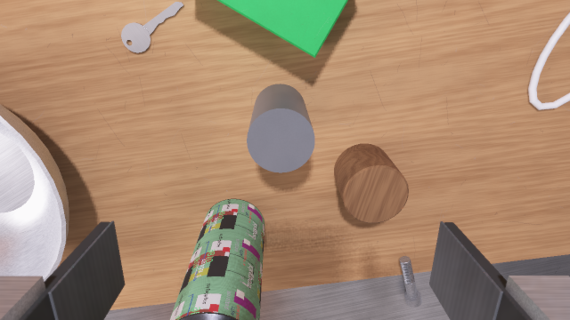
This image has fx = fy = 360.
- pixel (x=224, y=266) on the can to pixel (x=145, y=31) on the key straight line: 17.2 cm.
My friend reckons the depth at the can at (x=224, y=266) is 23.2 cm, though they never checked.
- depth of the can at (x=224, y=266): 22.4 cm.
